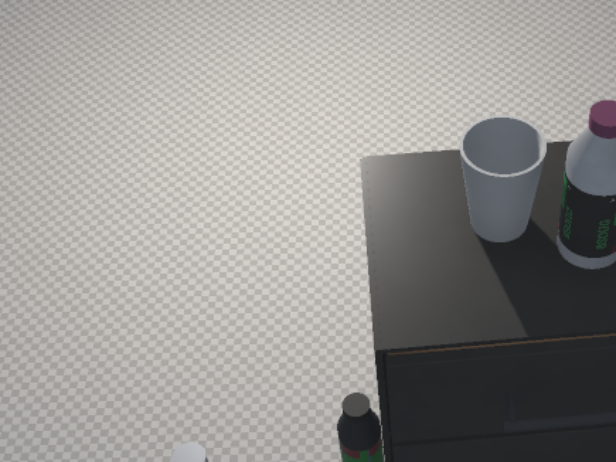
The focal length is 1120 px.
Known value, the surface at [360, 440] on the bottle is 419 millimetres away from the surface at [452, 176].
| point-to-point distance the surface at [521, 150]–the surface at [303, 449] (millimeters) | 663 |
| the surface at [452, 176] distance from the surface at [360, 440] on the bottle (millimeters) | 419 |
